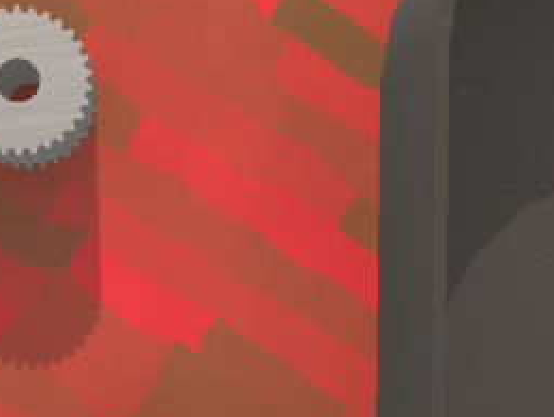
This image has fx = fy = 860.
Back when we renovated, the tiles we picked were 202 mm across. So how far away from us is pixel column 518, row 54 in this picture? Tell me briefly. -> The camera is separated from pixel column 518, row 54 by 210 mm.
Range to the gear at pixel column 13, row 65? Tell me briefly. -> The camera is separated from the gear at pixel column 13, row 65 by 177 mm.
